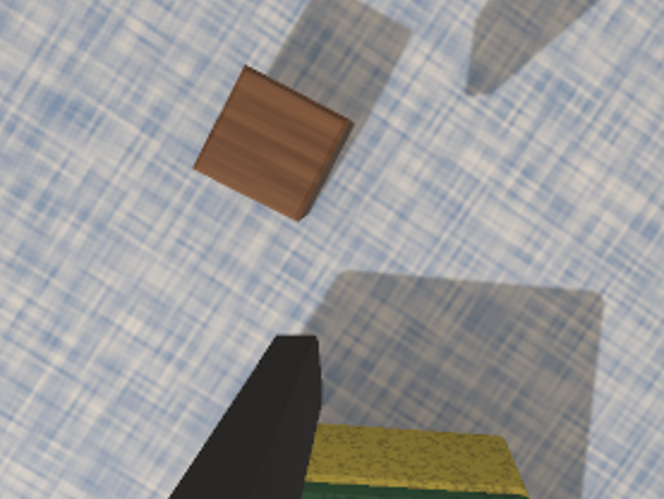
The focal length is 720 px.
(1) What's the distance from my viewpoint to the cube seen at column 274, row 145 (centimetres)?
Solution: 13.2 centimeters
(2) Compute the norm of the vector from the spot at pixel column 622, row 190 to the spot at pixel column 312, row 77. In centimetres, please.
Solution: 7.1 centimeters
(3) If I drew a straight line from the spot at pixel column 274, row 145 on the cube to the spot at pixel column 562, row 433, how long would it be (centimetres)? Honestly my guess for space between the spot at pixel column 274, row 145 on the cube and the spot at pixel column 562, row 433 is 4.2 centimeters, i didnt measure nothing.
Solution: 8.9 centimeters
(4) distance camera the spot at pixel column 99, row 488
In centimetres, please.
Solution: 16.5 centimeters
